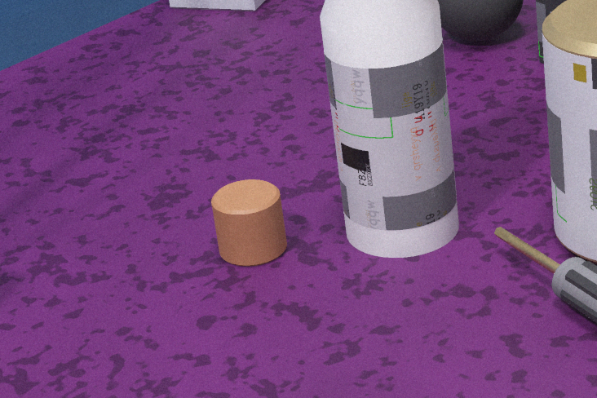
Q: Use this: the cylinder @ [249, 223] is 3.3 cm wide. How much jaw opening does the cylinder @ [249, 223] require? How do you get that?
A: Actual size = 3.3 cm (given)
No estimate is needed, so the answer is 3.3 cm.
